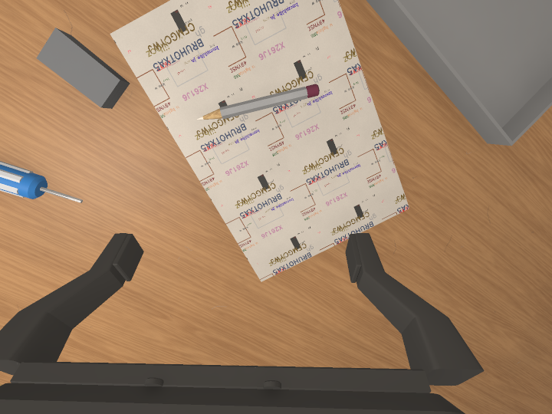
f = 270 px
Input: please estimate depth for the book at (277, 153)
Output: approximately 22 cm
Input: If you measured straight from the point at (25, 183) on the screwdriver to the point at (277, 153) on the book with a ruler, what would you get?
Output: approximately 20.1 cm
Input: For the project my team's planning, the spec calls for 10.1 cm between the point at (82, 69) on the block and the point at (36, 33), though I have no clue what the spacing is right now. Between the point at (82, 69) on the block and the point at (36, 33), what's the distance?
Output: approximately 4.9 cm
